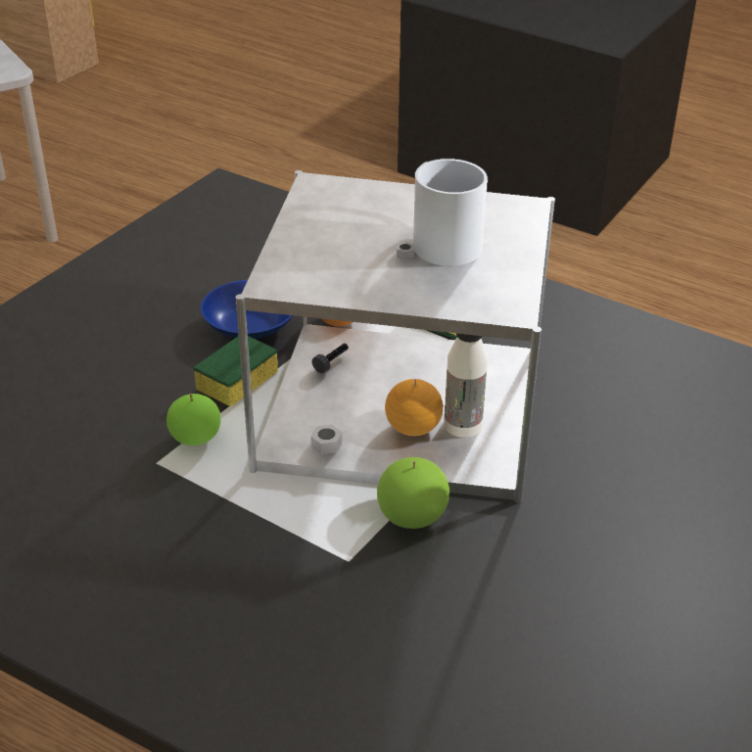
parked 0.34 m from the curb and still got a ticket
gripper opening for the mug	0.08 m
